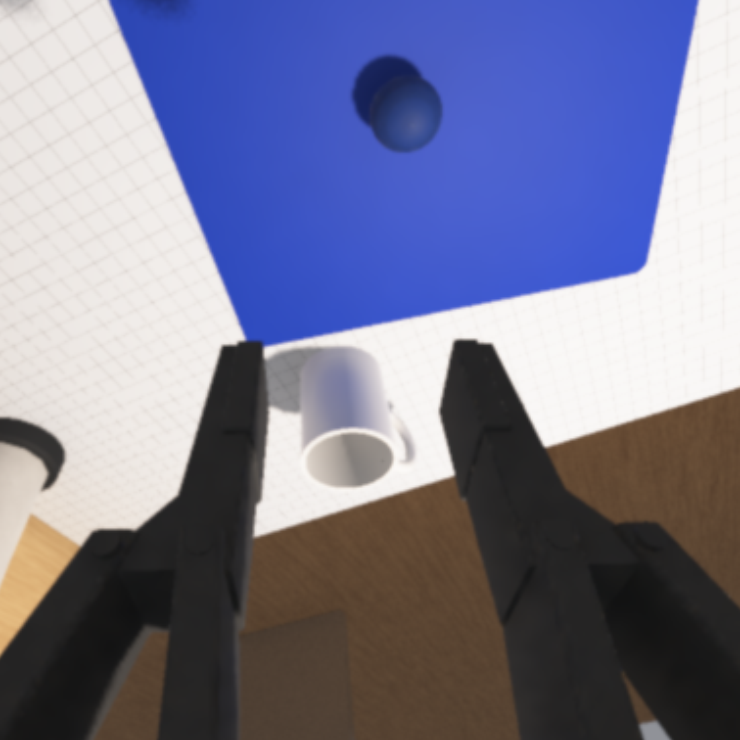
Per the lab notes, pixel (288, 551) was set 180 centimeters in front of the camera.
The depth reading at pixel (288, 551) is 180 centimeters.
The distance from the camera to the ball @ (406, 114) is 25 centimeters.
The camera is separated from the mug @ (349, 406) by 35 centimeters.
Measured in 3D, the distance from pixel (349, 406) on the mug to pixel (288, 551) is 158 centimeters.
